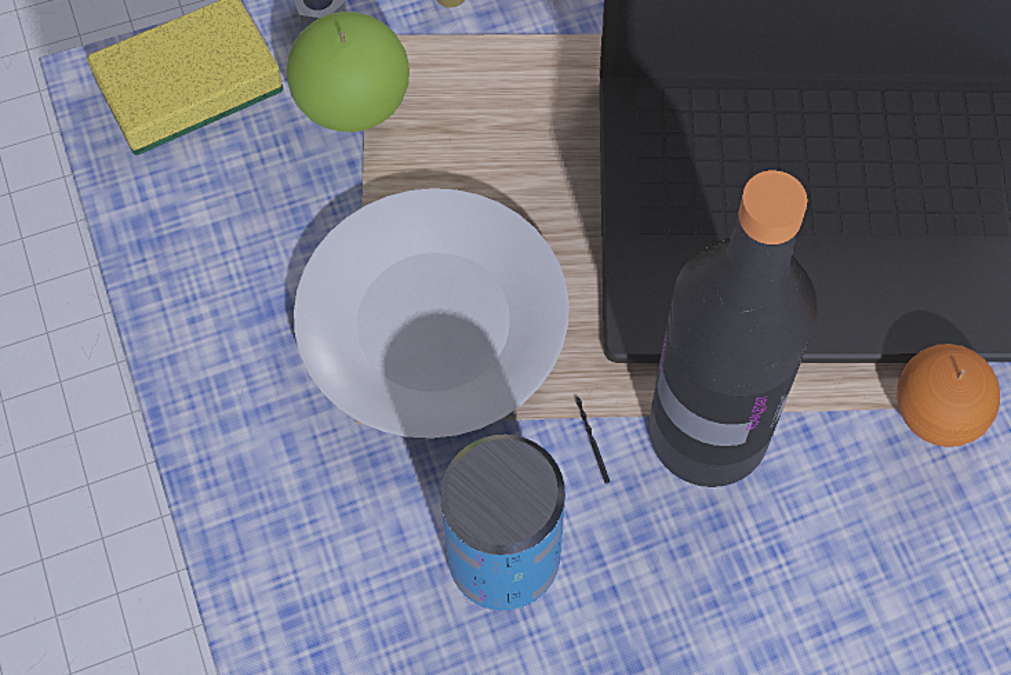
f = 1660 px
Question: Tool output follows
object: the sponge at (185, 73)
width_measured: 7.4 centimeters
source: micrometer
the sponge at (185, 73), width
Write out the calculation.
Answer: Physical size ≈ 7.4 cm, as given
So the width is 7.4 cm.
